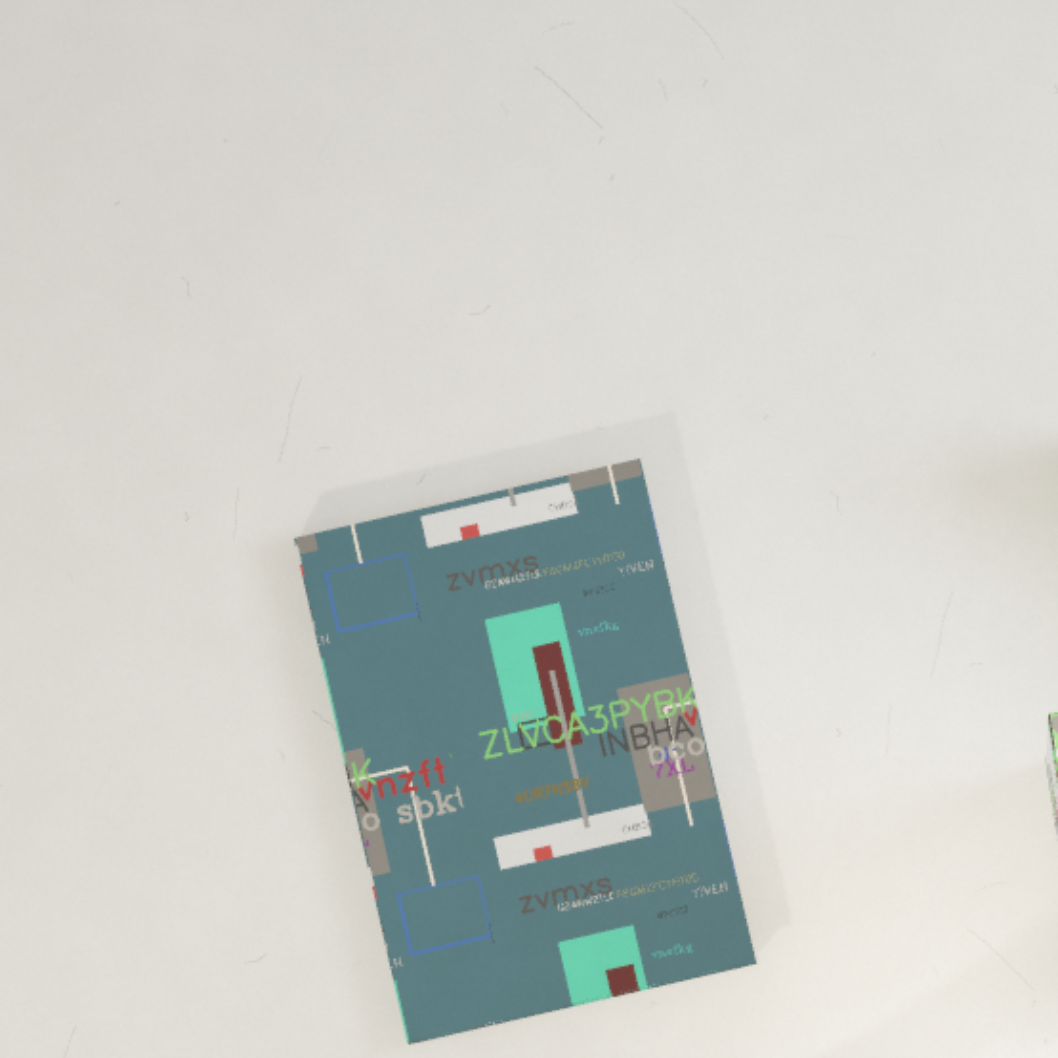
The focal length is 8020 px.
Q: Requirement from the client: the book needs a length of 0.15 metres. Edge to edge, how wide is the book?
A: around 0.15 metres
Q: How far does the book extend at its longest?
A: around 0.22 metres
